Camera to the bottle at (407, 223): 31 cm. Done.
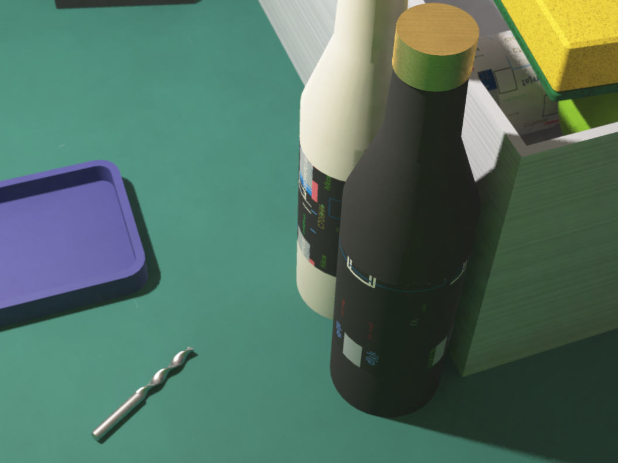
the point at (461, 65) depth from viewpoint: 27.3 cm
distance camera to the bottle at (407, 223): 31 cm
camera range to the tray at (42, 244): 44.6 cm
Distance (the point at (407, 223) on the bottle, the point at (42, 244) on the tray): 20.3 cm
